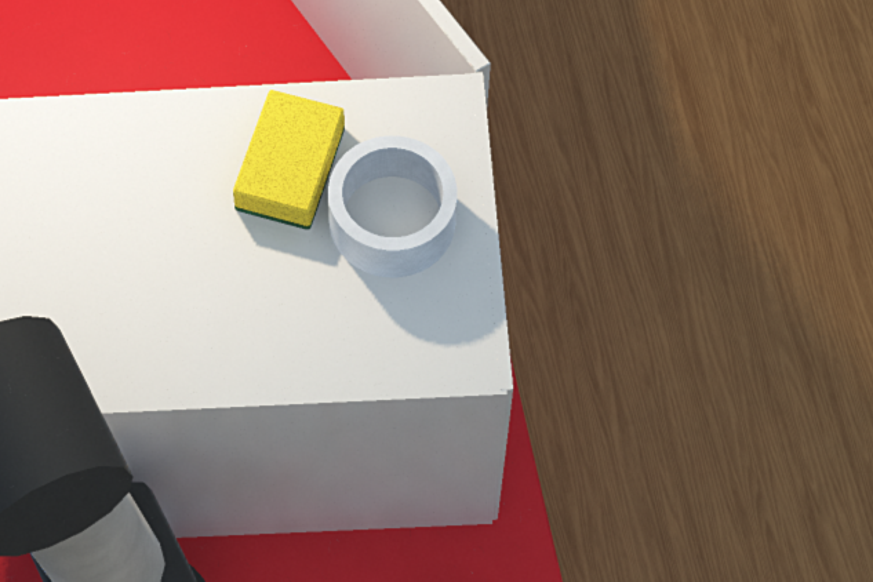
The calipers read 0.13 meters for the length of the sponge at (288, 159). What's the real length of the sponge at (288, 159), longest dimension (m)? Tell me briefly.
The overall length of the sponge at (288, 159) works out to 0.13 meters.
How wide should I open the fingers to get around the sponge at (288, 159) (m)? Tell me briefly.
The sponge at (288, 159) measures 0.08 meters across.
